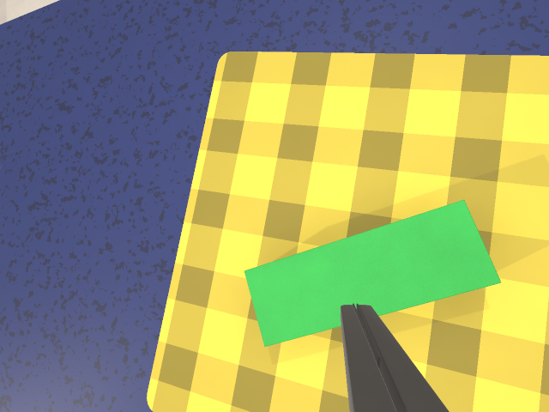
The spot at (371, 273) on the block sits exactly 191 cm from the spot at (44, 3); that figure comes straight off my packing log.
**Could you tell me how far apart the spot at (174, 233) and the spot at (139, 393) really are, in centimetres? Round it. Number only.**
12

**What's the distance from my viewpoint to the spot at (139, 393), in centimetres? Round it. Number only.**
25

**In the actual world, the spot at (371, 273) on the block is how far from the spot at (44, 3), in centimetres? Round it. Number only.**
191

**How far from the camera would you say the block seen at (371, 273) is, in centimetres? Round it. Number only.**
19

